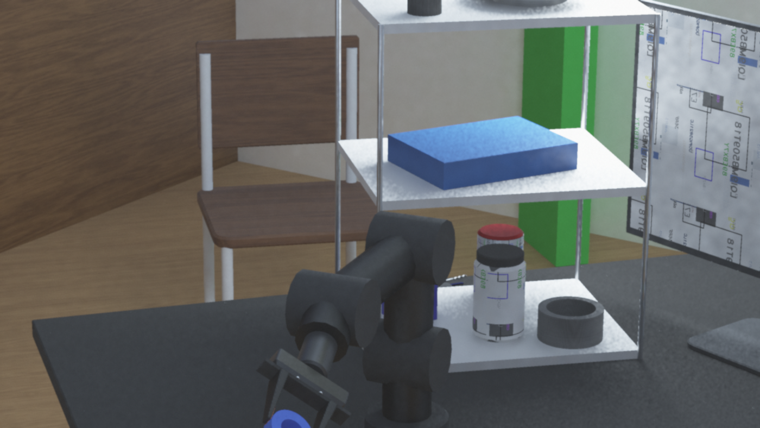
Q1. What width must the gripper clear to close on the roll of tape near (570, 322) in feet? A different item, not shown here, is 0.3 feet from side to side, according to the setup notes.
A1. approx. 0.3 feet

